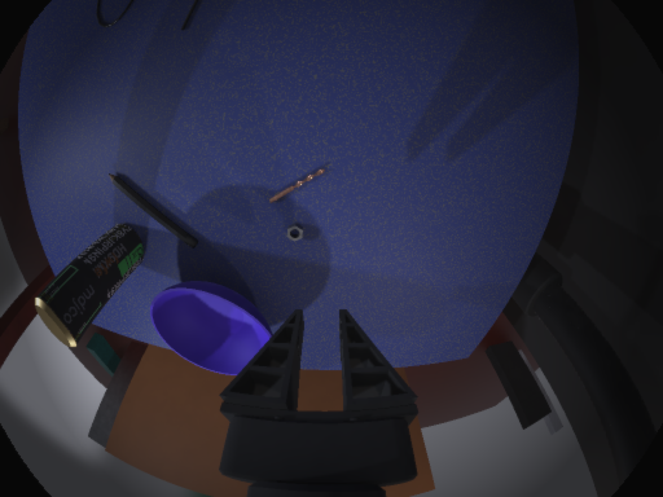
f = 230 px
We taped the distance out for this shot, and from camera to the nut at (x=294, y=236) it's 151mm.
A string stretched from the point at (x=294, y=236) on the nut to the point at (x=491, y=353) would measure 1991mm.
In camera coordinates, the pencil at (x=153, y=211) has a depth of 130mm.
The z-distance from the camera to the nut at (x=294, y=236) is 151mm.
